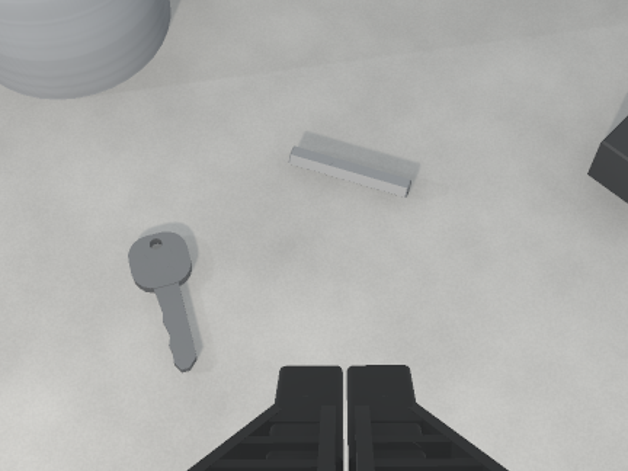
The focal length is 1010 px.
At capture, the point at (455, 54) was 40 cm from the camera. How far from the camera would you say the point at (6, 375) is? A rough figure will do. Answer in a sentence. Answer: The camera is separated from the point at (6, 375) by 34 cm.
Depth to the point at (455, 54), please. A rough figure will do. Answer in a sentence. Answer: The distance between the lens and the point at (455, 54) is 40 cm.
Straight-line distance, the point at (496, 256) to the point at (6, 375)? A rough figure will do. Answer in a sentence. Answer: The segment joining the point at (496, 256) and the point at (6, 375) has a length of 17 cm.
